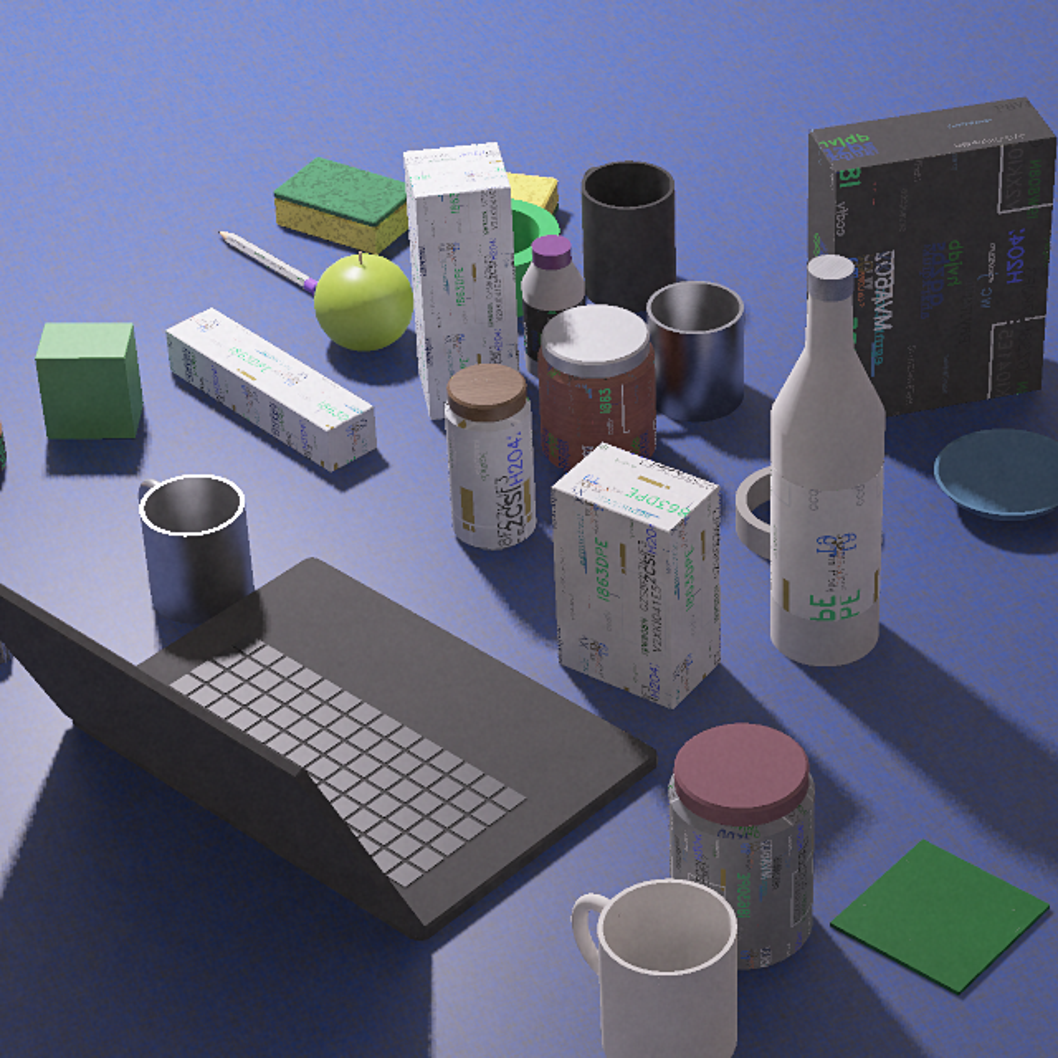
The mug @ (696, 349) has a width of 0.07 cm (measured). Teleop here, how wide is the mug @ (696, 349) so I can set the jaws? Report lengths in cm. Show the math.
0.07 cm can't be right, so I'll go by the picture.
Depth ≈ 252.5 cm
Endpoints: (655, 351), (743, 351)
Span in the image = 743 - 655 = 88 px
Focal length ≈ 3360 px
Real span = depth · span in the image / focal length = 252.5 · 88 / 3360 = 6.6 cm
